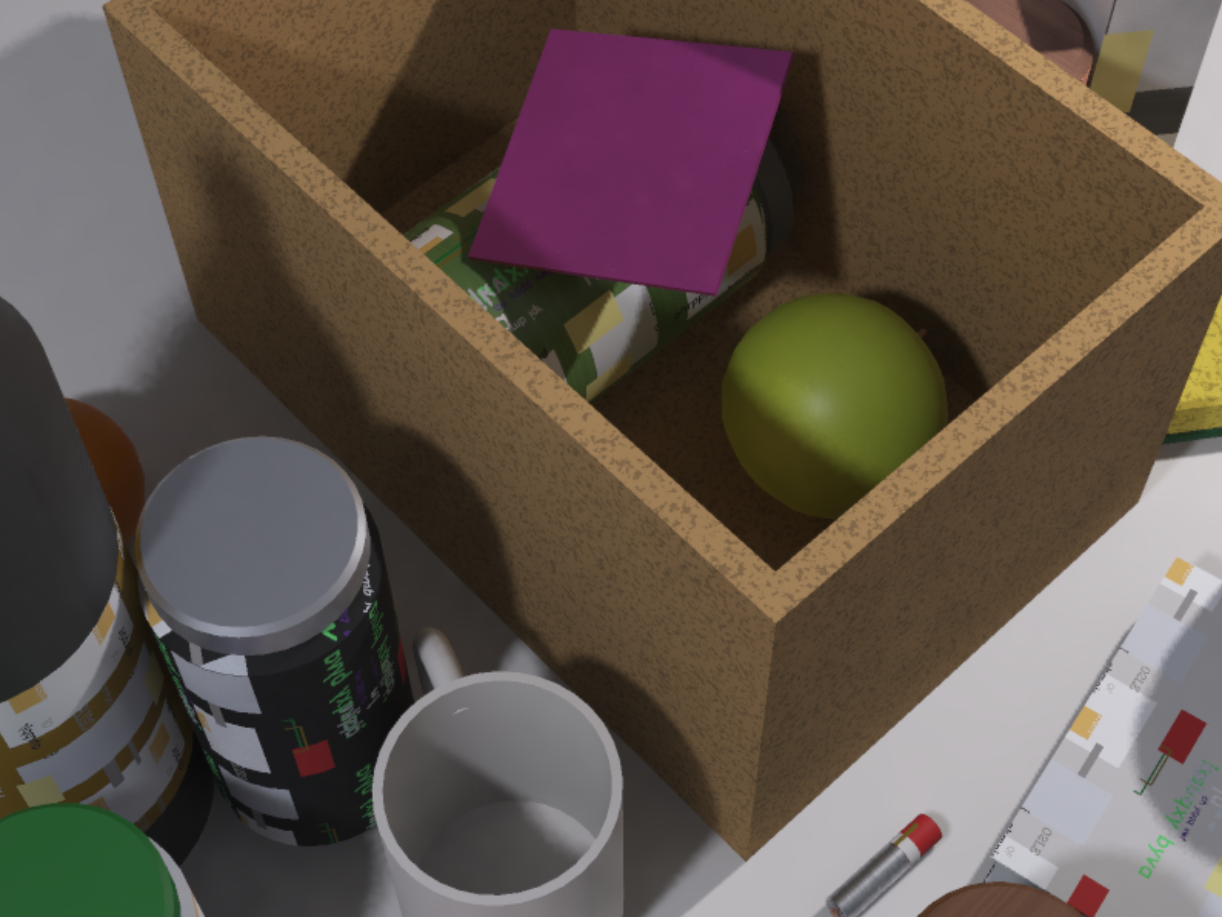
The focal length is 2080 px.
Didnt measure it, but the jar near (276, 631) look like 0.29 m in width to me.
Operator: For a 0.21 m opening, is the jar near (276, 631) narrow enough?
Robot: yep
